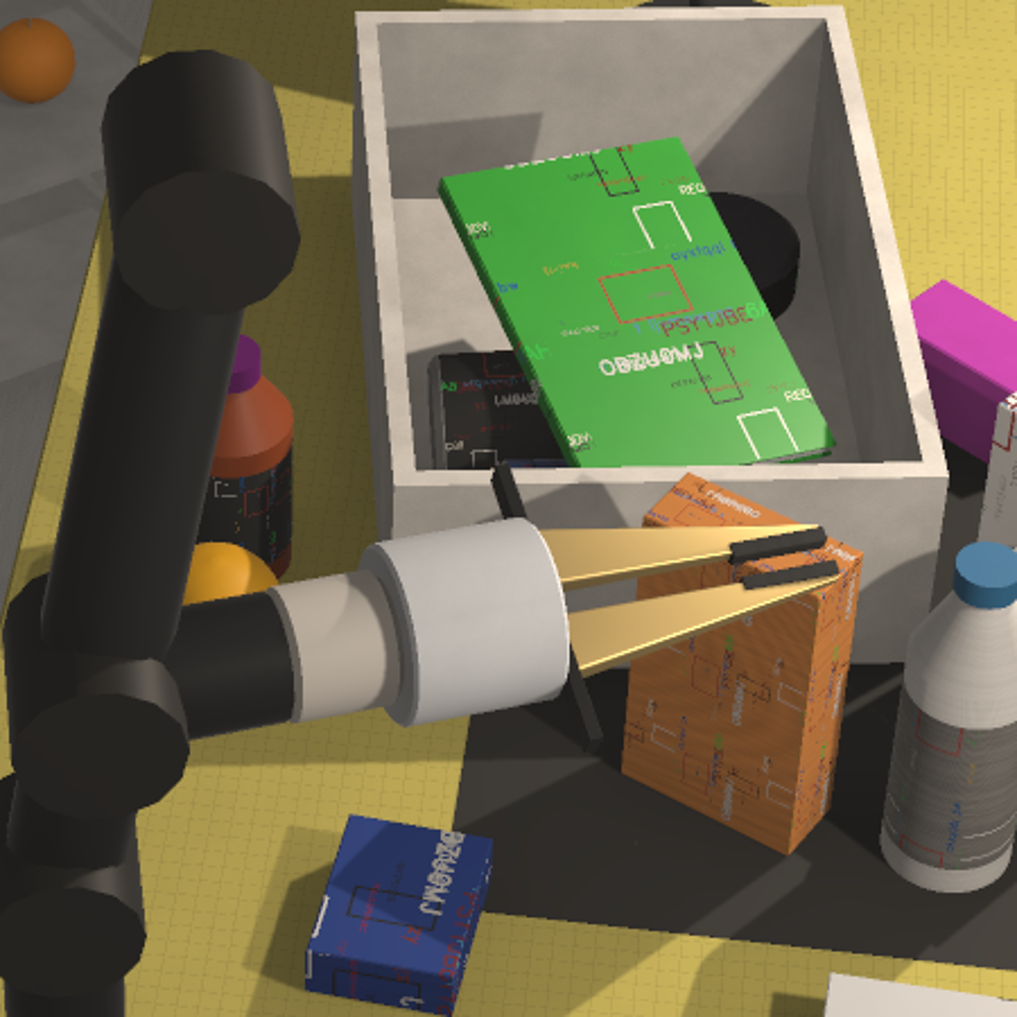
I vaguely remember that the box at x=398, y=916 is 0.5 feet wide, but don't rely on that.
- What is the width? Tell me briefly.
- It's about 0.2 feet across.
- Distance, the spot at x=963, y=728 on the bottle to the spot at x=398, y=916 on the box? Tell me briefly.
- My estimate is 0.9 feet.
